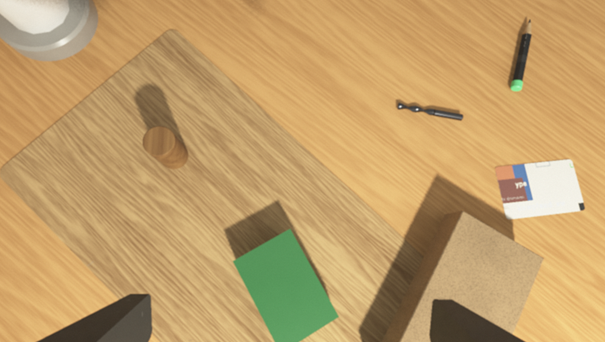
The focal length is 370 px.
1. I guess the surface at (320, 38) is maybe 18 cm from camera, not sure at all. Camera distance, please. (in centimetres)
39.8
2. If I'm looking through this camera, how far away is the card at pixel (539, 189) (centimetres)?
37.8
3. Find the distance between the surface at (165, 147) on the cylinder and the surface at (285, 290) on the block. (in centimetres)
15.6
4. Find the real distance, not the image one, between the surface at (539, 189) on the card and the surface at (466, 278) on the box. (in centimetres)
14
